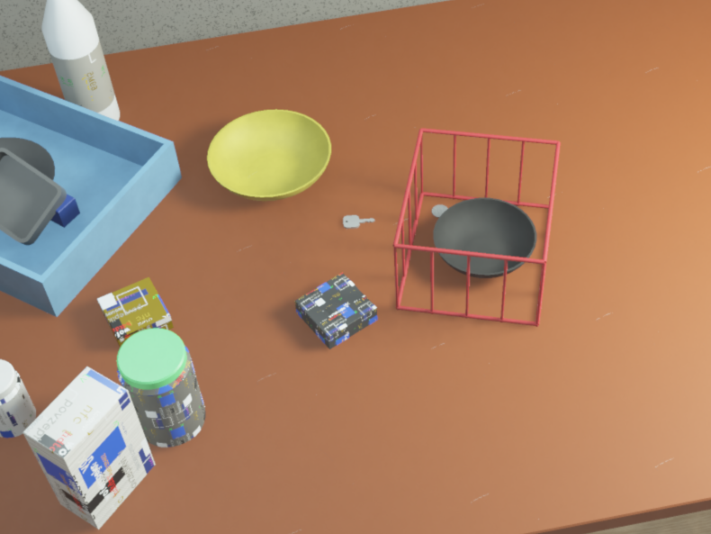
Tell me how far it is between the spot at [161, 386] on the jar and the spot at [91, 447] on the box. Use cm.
My estimate is 11 cm.

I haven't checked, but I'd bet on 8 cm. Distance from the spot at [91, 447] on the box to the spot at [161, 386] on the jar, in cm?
Roughly 11 cm.

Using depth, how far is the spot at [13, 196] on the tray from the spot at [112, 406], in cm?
Close to 51 cm.

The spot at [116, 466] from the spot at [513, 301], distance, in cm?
My estimate is 57 cm.

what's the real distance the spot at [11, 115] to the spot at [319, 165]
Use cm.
It's about 53 cm.

